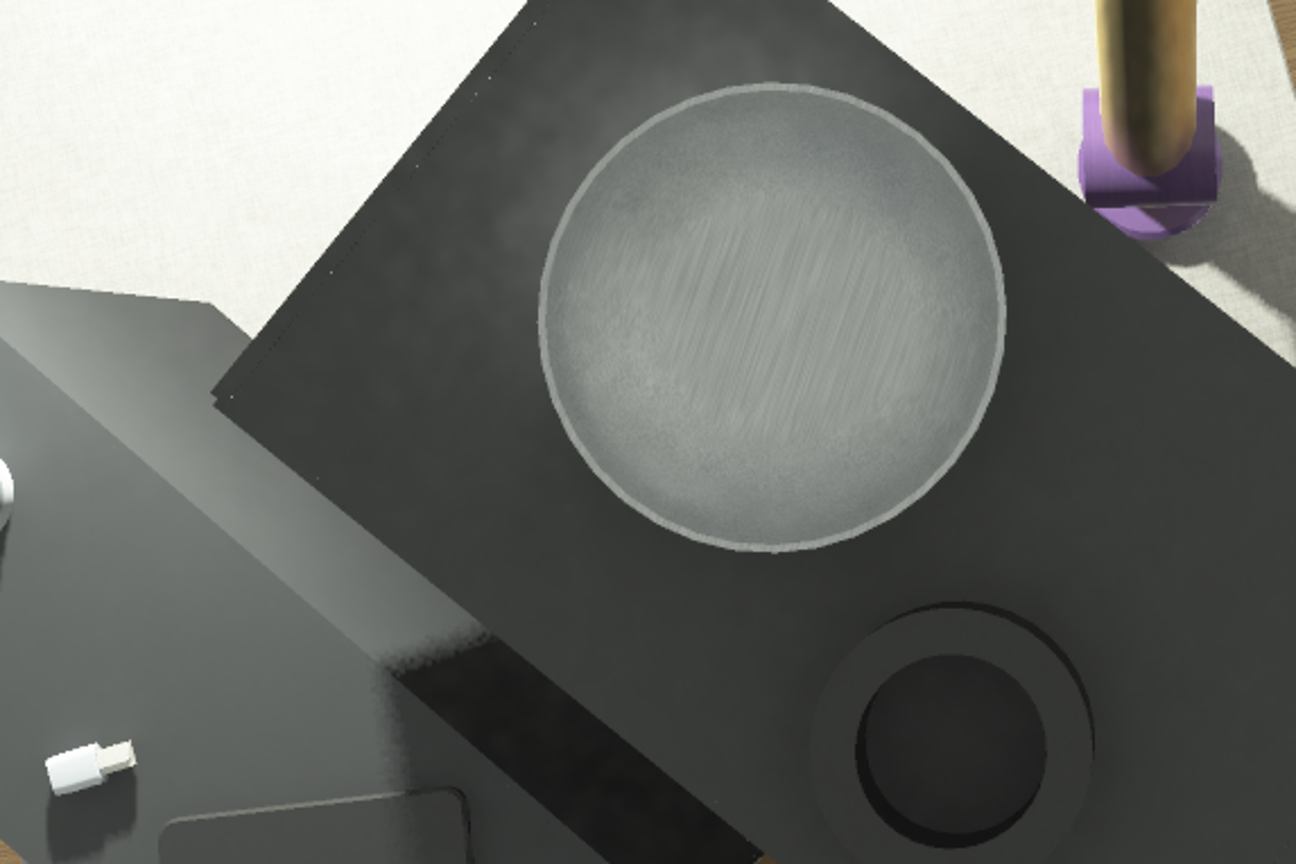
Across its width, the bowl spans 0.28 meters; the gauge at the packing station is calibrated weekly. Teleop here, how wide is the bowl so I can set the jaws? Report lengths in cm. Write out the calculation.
Physical span = 28.0 cm (your figure)
There's nothing to calculate: the width is 28.0 cm.
